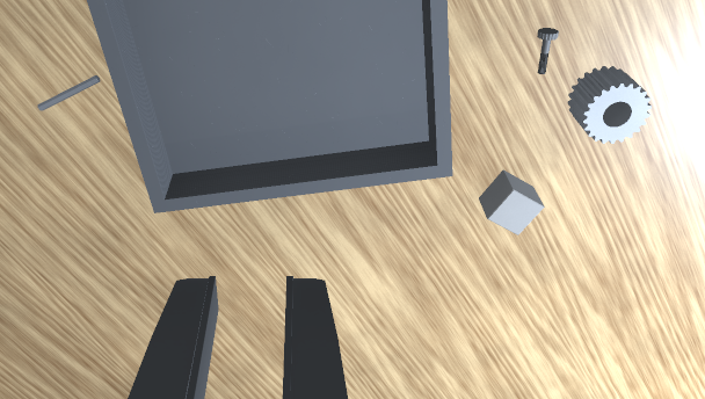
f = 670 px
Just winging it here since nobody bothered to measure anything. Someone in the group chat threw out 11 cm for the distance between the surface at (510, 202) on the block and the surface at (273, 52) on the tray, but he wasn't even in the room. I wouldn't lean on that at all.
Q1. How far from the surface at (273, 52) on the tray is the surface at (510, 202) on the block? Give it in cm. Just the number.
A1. 14.8

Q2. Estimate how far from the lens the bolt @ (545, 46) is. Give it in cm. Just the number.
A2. 33.5

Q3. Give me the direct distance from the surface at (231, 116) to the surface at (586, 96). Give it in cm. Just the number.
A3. 17.9

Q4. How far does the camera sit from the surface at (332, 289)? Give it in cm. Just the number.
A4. 41.8

